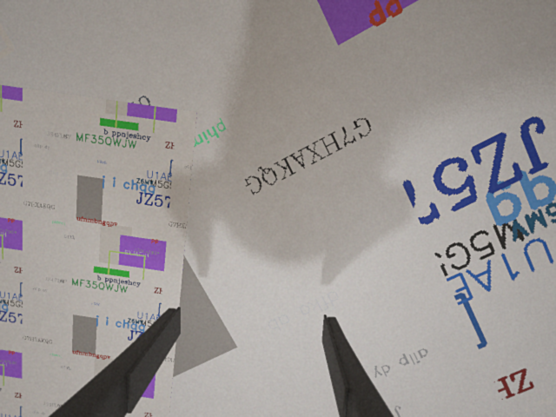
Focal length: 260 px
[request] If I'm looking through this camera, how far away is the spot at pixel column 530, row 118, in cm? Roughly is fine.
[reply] 13 cm
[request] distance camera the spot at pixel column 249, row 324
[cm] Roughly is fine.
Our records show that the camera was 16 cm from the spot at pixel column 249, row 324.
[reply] 16 cm
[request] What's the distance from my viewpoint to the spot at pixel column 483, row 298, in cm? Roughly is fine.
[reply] 15 cm
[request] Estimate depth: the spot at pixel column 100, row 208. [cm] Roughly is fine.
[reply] 15 cm
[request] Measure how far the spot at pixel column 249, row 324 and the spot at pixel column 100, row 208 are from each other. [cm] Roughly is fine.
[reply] 11 cm
